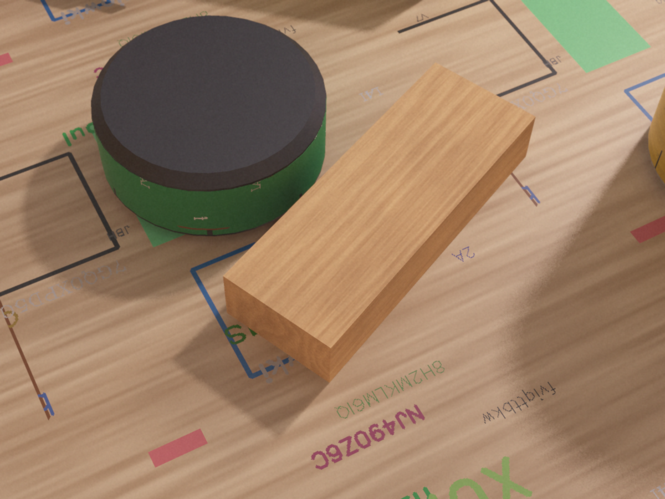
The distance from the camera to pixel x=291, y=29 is 18.7 inches.
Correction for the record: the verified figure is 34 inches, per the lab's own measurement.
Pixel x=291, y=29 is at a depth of 34 inches.
